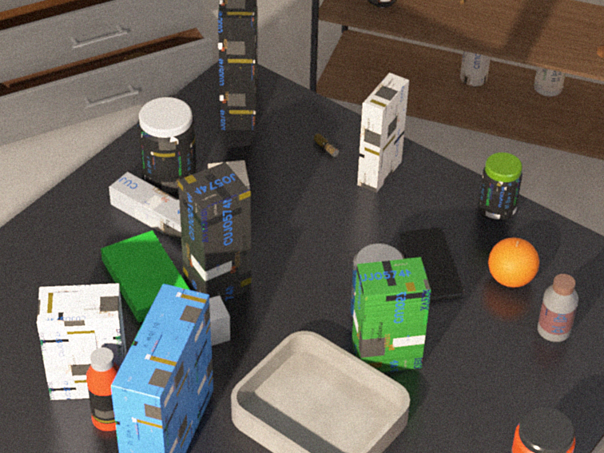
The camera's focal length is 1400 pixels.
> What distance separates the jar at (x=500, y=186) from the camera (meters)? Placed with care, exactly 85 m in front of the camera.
About 2.14 m, going by the photo. Is 85 m a typo?
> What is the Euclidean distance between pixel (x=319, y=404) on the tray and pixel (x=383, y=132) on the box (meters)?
approximately 0.46 m
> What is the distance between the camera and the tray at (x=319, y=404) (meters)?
approximately 1.93 m
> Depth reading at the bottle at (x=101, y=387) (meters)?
approximately 1.83 m
